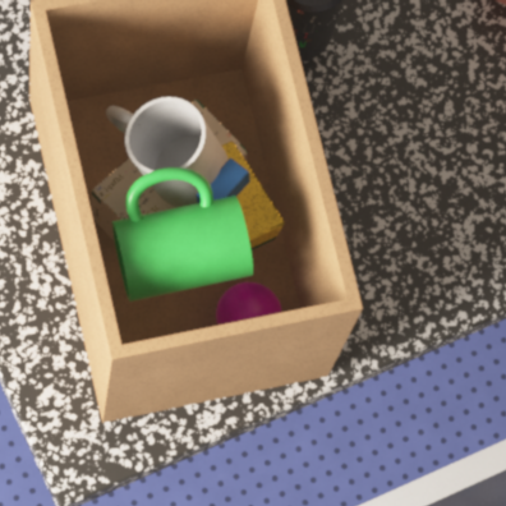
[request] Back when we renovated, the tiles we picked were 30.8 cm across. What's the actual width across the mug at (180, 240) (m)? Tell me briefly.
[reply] Something like 0.1 m.
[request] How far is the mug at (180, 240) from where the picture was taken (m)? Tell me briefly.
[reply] 1.87 m, roughly.
